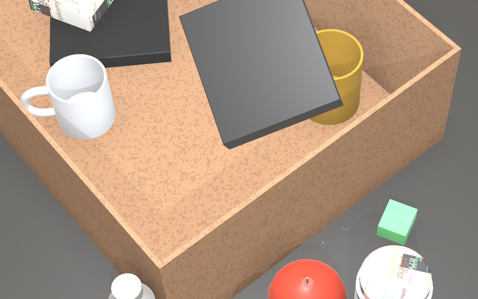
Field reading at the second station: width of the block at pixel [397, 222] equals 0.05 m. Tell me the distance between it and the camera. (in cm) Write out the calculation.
Real size ≈ 5.0 cm (your figure)
Edge pixels: (382, 216), (411, 227)
Size in pixels = √((411 - 382)² + (227 - 216)²) = 31 px
Focal length ≈ 1080 px
Distance = focal length × real size / size in pixels = 1080 × 5.0 / 31 = 174.2 cm
